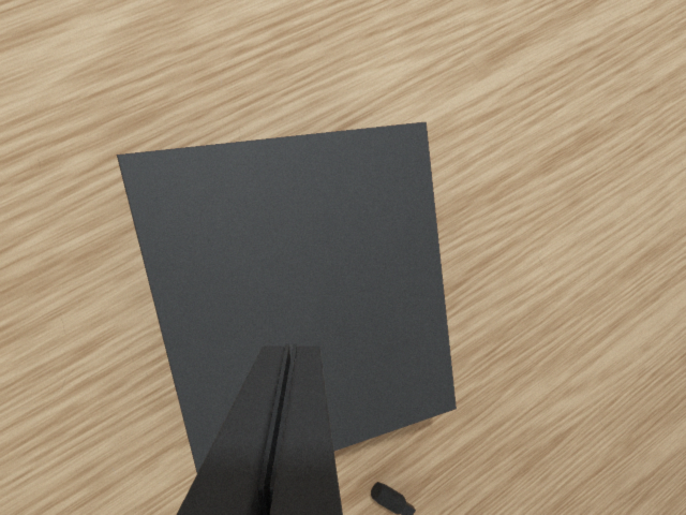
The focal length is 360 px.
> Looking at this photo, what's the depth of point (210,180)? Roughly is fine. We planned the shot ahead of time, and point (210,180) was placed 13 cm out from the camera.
13 cm
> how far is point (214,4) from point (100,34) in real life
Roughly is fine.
approximately 5 cm
